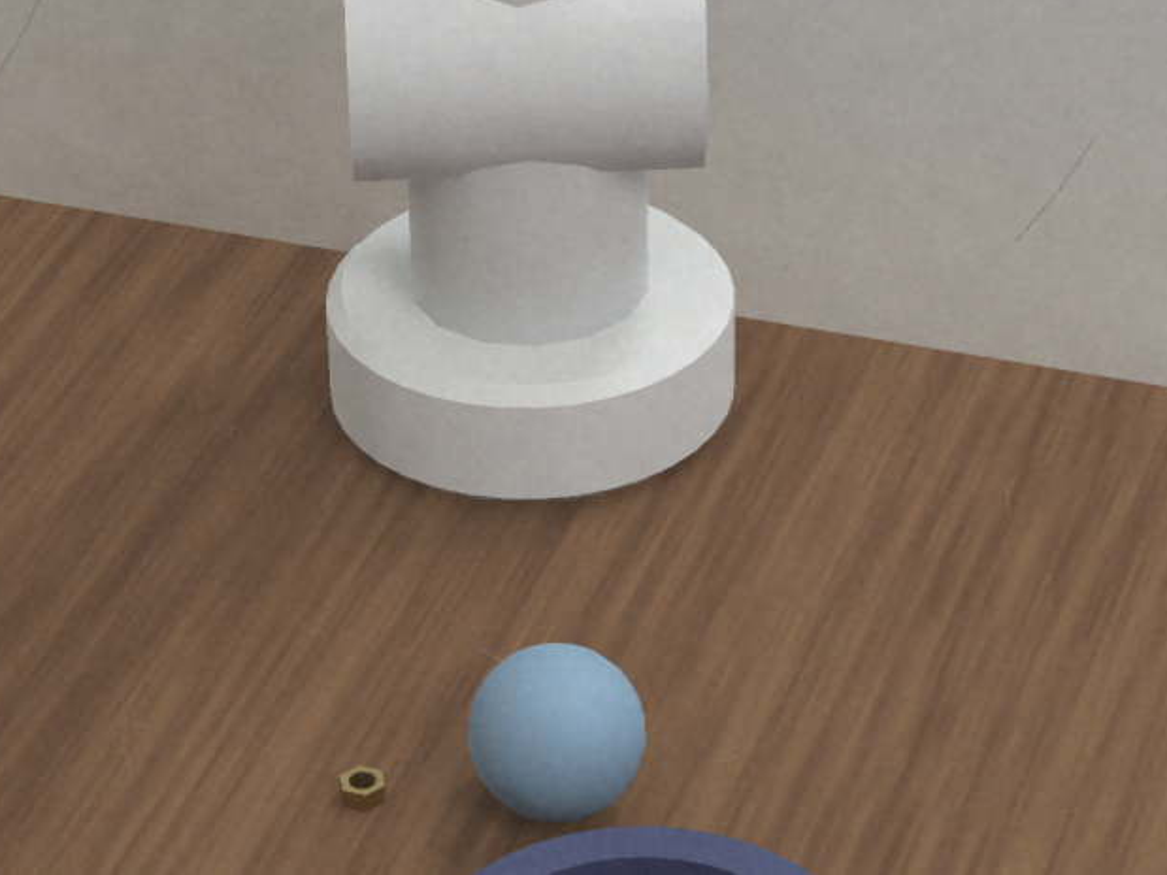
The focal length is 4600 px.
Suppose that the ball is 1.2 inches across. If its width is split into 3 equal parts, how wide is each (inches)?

0.4 inches

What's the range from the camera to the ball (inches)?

31.3 inches

